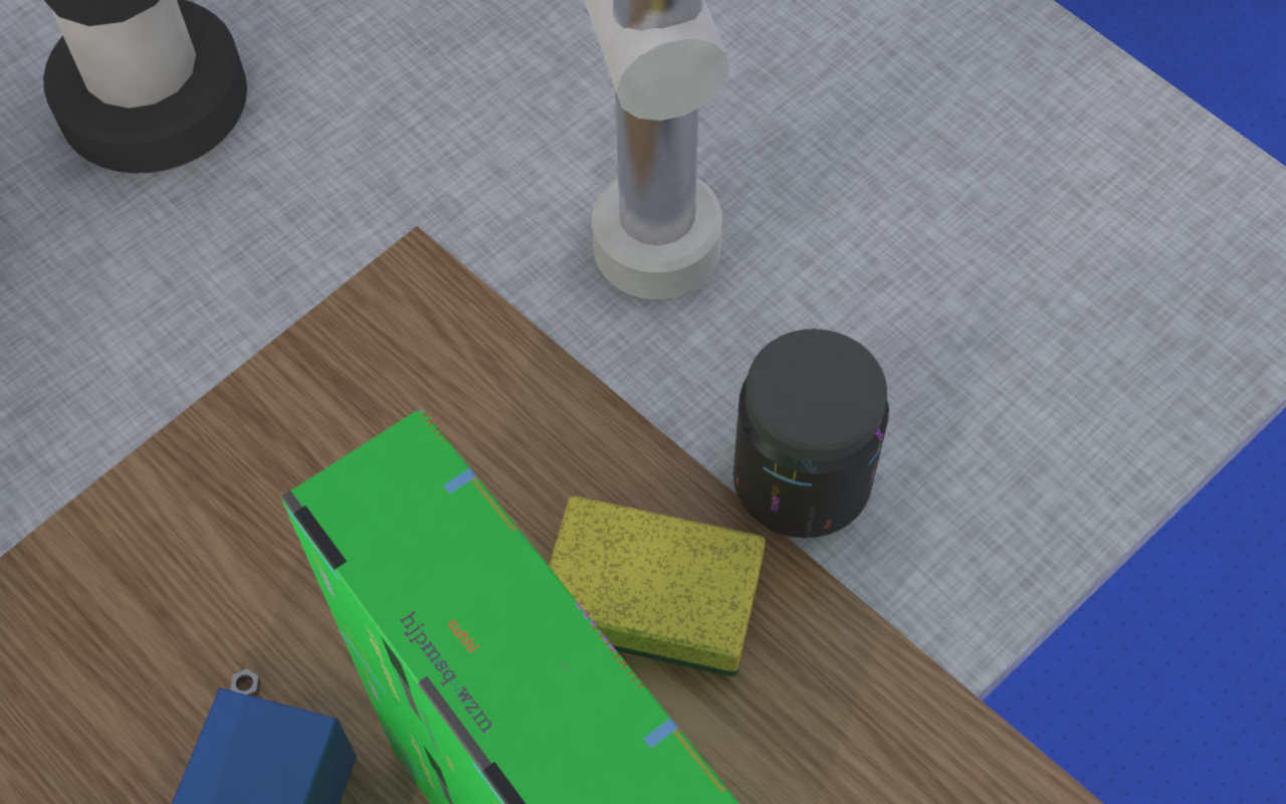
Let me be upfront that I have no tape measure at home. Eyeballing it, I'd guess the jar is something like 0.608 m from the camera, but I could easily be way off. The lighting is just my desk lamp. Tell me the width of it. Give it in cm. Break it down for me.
Depth ≈ 80.8 cm
Opposite edges: (737, 415), (880, 450)
Size in pixels = √((880 − 737)² + (450 − 415)²) = 147 px
Focal length ≈ 1680 px
Real size = depth × size in pixels ÷ focal length = 80.8 × 147 ÷ 1680 = 7.1 cm
